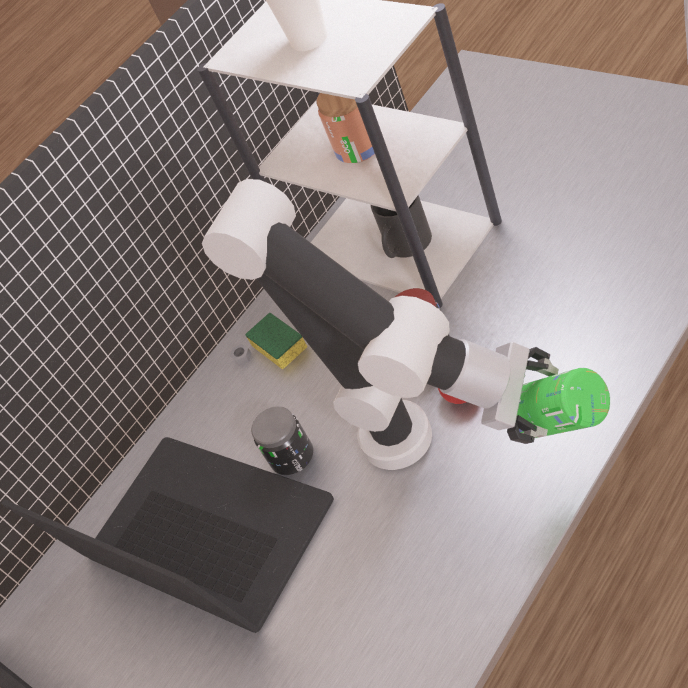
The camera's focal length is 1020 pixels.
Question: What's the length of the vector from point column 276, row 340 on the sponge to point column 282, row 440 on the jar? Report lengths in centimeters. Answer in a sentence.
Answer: The 3D distance between point column 276, row 340 on the sponge and point column 282, row 440 on the jar comes to 27 cm.

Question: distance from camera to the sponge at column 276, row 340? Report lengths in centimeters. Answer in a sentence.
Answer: Along the camera's viewing axis, the sponge at column 276, row 340 is 180 cm out.

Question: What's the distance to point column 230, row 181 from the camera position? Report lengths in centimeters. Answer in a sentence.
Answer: The distance between the lens and point column 230, row 181 is 210 cm.

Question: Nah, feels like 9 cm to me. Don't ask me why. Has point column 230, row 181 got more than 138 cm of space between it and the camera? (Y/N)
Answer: Y

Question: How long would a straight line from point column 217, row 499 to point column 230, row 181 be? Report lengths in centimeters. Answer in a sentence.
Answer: In the real scene, point column 217, row 499 and point column 230, row 181 are separated by 74 cm, point to point.

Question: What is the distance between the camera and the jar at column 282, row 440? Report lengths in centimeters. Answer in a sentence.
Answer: The jar at column 282, row 440 has a depth from the camera of 158 cm.

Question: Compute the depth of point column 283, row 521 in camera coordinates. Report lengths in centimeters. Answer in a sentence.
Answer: Point column 283, row 521 sits 158 cm from the camera.

